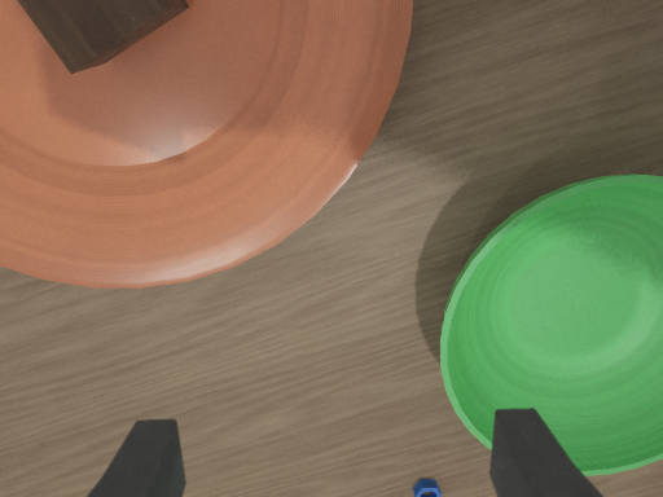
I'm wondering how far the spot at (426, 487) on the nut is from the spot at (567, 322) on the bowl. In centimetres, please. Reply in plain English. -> The vector from the spot at (567, 322) on the bowl to the spot at (426, 487) on the nut has a length of 11.3 centimetres.
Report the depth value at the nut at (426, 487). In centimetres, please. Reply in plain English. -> Seen from the camera, the nut at (426, 487) lies at a depth of 32.9 centimetres.
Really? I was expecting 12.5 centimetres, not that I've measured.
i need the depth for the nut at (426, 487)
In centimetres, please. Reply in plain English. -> The camera depth at the nut at (426, 487) is 32.9 centimetres.
